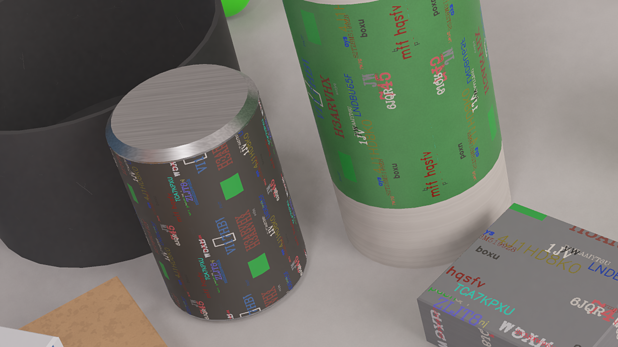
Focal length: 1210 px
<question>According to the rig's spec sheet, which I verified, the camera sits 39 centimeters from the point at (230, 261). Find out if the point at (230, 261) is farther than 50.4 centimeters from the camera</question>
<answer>no</answer>
